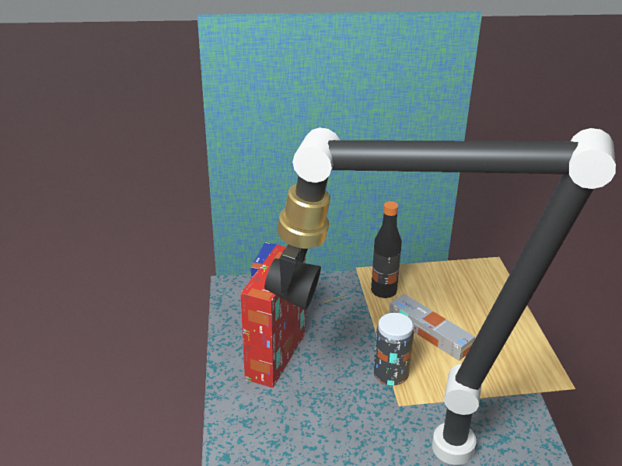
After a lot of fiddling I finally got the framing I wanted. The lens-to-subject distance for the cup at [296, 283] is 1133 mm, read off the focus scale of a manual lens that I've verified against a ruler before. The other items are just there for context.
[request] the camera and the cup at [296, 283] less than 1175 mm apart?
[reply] Yes
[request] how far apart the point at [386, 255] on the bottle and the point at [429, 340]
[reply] 188 mm
